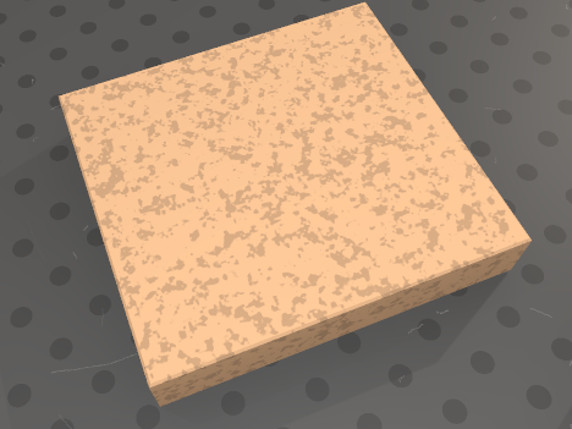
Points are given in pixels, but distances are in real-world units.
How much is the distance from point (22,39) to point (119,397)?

0.167 m

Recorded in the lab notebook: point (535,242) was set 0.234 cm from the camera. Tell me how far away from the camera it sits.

It looks closer to 0.234 m, so I'd double-check that 0.234 cm.

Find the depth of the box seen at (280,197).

0.215 m

